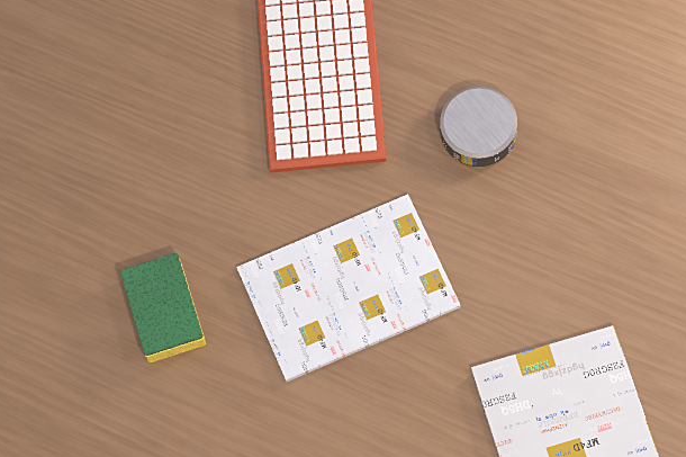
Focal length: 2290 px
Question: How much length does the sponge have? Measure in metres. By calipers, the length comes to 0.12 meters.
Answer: 0.12 meters.

